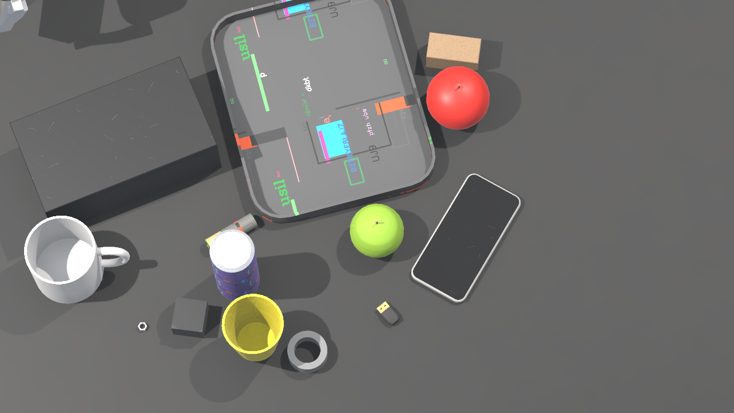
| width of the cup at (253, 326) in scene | 0.08 metres |
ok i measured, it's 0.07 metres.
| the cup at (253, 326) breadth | 0.07 metres |
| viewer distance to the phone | 2.71 metres |
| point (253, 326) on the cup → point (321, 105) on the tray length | 0.27 metres |
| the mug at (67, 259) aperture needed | 0.1 metres |
